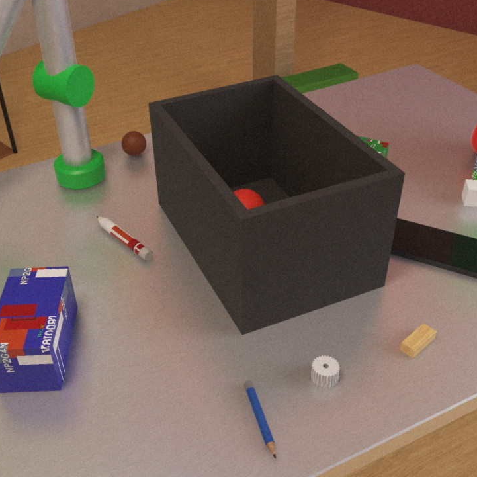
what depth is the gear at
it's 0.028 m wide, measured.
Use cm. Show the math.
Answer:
Physical size = 2.8 cm, as given
Edges: (311, 369), (338, 373)
Size in the image = √((338 - 311)² + (373 - 369)²) = 27 px
Focal length ≈ 620 px
Distance from the camera = focal length · physical size / size in the image = 620 · 2.8 / 27 = 64.3 cm
